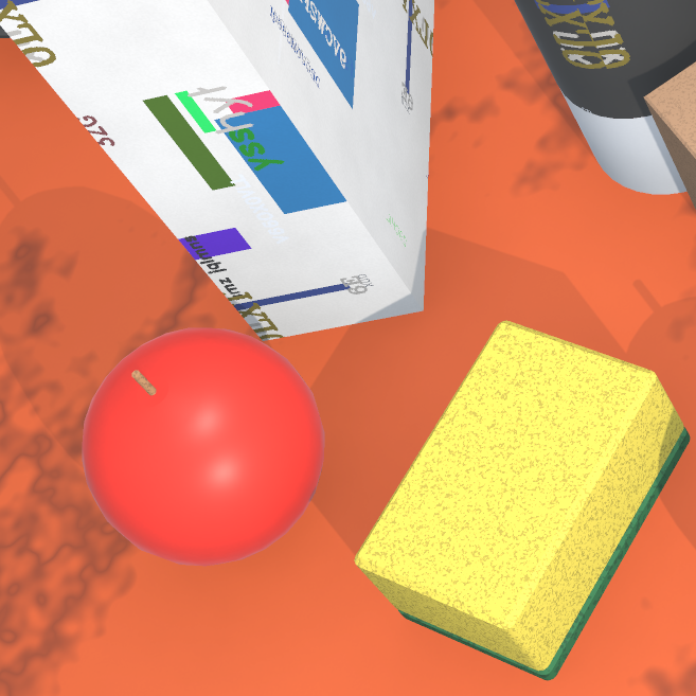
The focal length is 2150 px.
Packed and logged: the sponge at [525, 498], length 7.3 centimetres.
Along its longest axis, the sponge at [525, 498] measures 7.3 centimetres.
